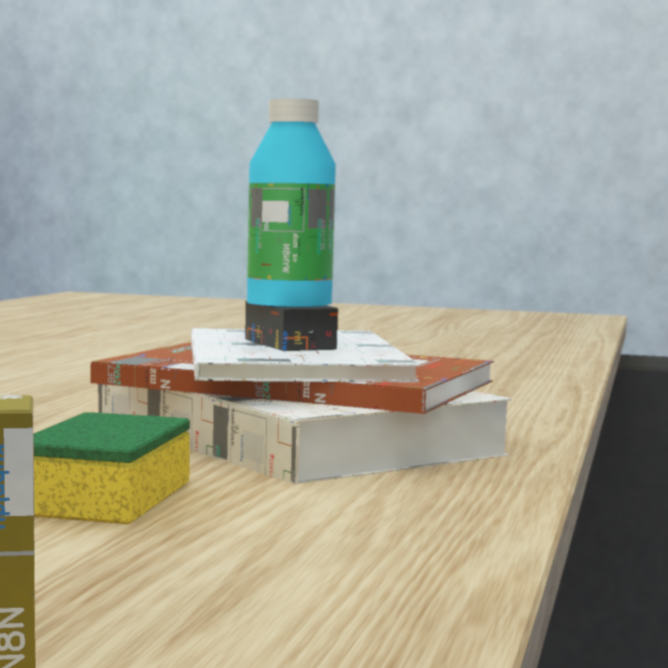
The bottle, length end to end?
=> ~12.1 cm
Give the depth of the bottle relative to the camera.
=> ~73.1 cm
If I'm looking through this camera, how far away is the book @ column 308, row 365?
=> ~68.2 cm
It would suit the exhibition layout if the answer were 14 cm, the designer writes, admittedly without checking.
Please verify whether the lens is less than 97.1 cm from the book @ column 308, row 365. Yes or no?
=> yes
